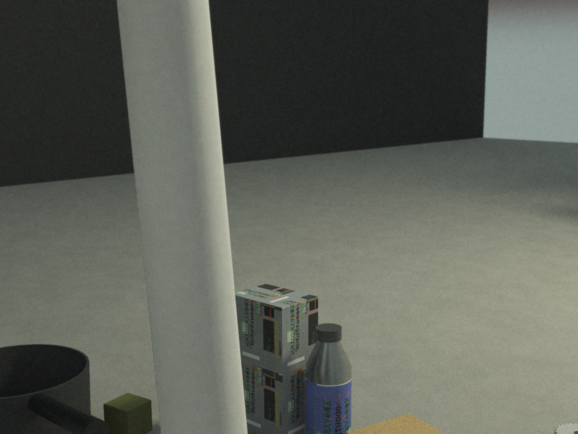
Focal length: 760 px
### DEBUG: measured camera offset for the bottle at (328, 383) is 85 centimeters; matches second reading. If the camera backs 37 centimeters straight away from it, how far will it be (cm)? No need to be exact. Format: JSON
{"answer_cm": 122}

